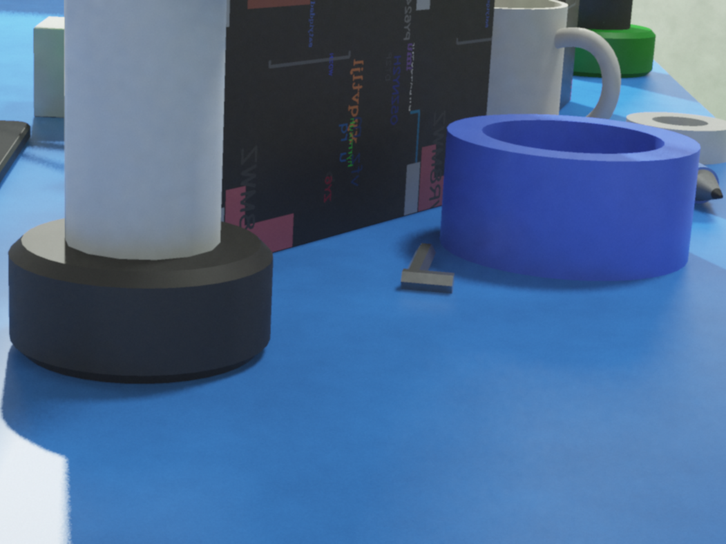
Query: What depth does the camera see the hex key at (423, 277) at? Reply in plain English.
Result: The camera is 22.4 inches from the hex key at (423, 277).
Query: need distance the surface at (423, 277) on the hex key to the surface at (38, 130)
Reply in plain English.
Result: It's about 13.7 inches.
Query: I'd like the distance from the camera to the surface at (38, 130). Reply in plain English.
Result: That's 33.2 inches.
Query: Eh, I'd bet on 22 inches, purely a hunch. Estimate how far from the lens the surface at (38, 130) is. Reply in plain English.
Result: Looks like 33.2 inches.
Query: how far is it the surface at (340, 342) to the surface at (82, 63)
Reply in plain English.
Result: About 5 inches.
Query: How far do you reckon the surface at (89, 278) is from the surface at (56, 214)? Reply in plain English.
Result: Somewhere around 8.6 inches.
